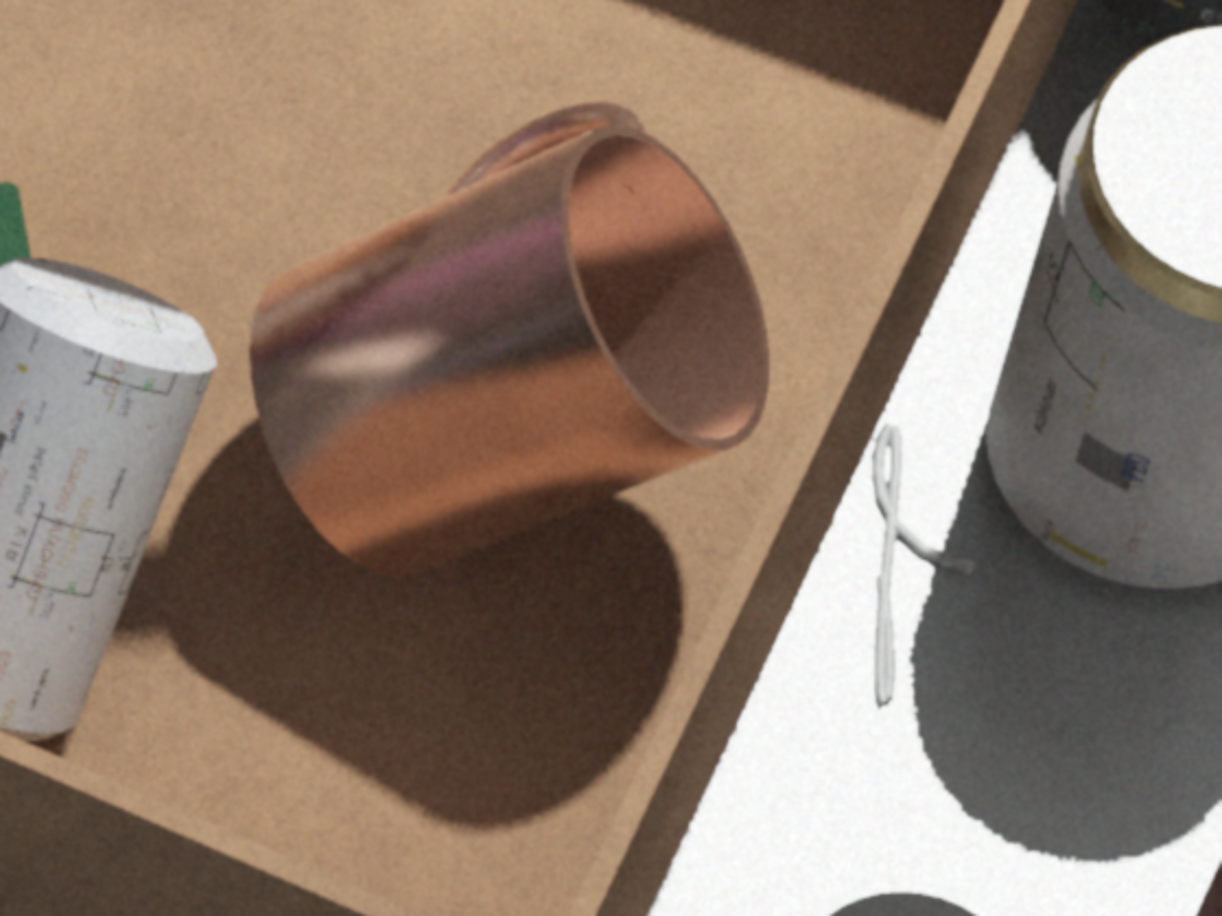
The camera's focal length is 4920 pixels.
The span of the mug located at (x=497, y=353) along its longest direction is 0.13 m.
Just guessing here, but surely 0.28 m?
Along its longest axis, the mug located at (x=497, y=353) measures 0.13 m.
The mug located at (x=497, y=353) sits 1.22 m from the camera.
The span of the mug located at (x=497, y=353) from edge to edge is 0.09 m.
